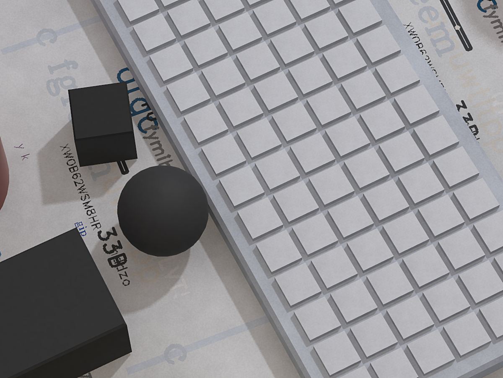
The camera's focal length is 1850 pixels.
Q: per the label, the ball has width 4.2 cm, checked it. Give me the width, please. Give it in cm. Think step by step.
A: Physical span = 4.2 cm (given)
So the width is 4.2 cm.
